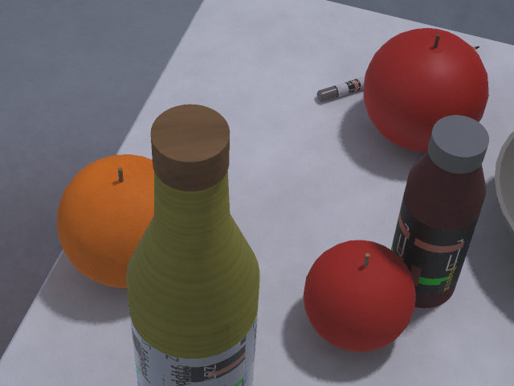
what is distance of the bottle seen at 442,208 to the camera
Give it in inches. 21.4
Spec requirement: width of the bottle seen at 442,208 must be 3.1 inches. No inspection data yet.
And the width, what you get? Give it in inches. 1.7
